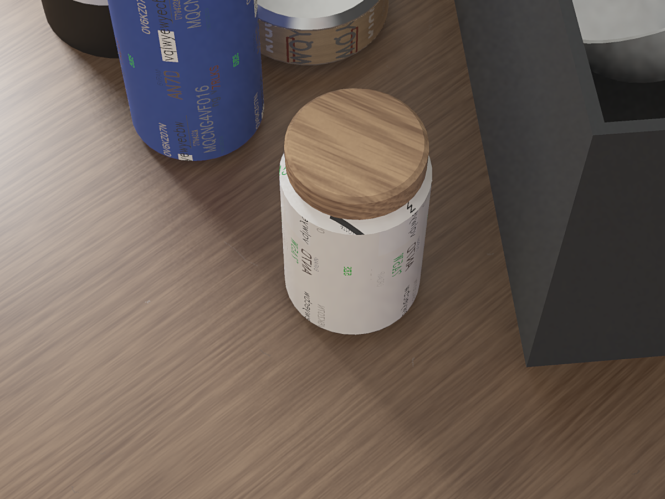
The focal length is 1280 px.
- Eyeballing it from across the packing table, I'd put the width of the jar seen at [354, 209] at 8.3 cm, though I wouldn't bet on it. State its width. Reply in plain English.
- Maybe 6 cm.
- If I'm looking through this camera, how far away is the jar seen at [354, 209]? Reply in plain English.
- Approximately 49.6 cm.
